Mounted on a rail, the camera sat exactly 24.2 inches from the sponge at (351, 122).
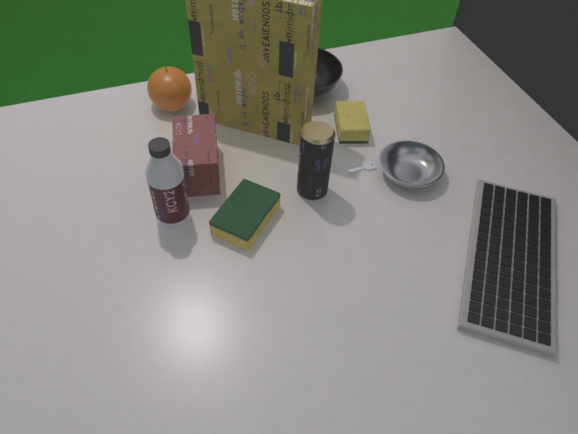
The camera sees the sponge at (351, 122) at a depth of 24.2 inches.
